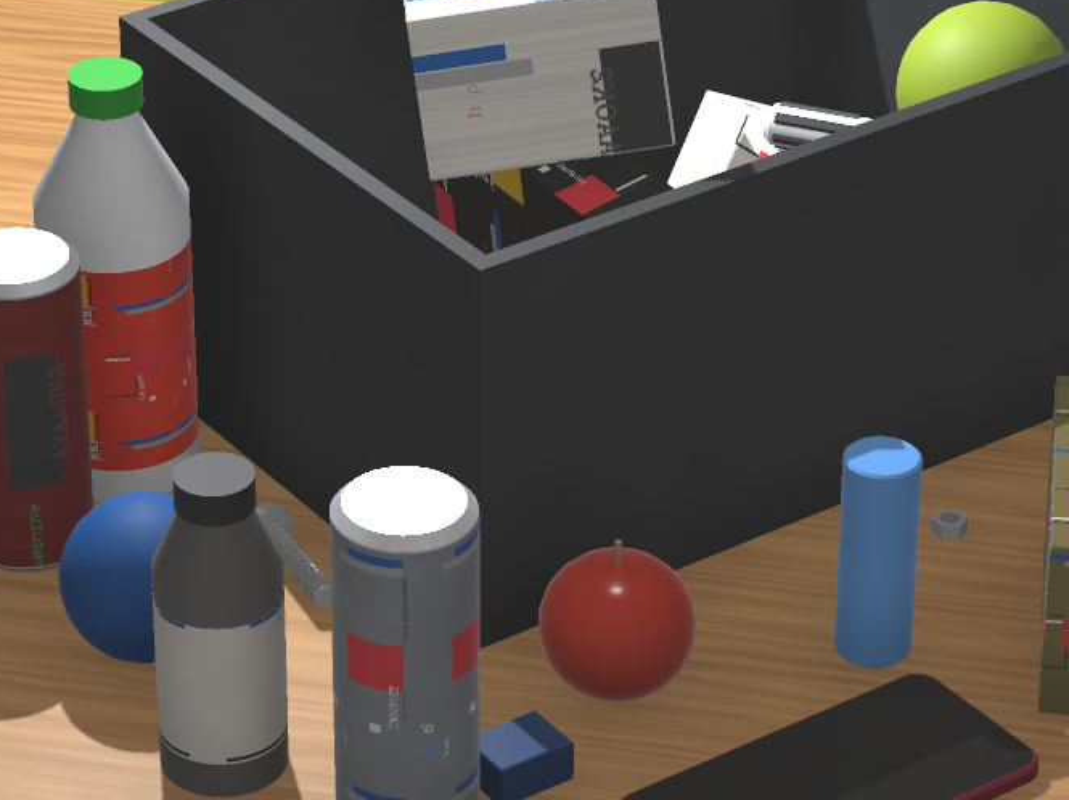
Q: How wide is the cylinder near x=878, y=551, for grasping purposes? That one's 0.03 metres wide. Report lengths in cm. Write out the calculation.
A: Real size = 3.0 cm (your figure)
There's nothing to calculate: the width is 3.0 cm.
